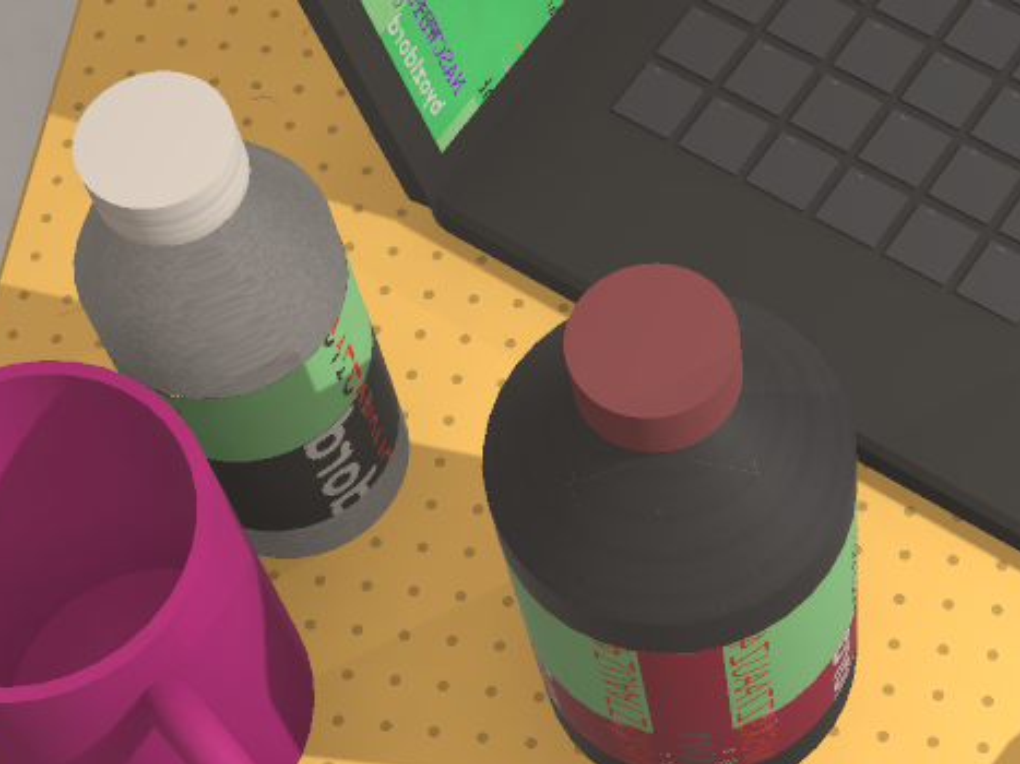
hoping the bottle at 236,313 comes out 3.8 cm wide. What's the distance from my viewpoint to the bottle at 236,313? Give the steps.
True span ≈ 5.0 cm
Endpoints: (117, 370), (346, 256)
Span in pixels = sqrt((346 - 117)^2 + (370 - 256)^2) = 256 px
Focal length ≈ 2540 px
Depth = focal length * true span / span in pixels = 2540 * 5.0 / 256 = 49.6 cm
